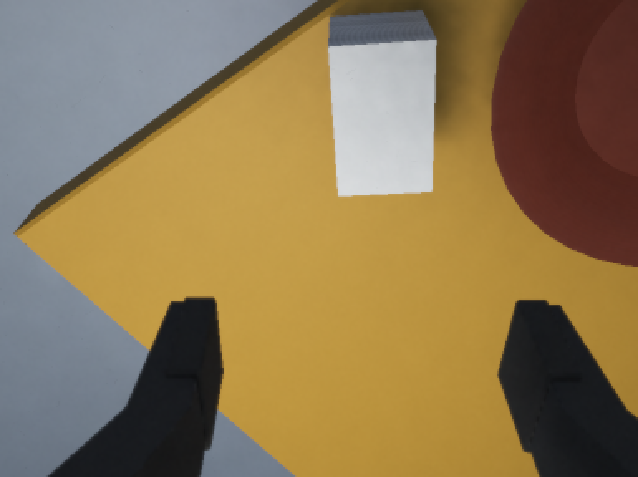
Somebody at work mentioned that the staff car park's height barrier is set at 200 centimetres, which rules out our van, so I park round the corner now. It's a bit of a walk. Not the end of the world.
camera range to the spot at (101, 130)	113.9 centimetres
